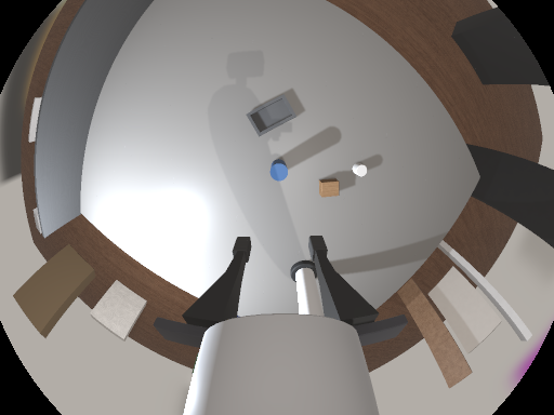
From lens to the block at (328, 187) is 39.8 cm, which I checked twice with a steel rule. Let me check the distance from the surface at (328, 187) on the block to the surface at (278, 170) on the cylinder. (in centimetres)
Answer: 12.6 centimeters
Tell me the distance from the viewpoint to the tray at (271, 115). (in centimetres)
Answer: The depth is 36.2 centimeters.
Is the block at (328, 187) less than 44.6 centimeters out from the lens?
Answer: Yes
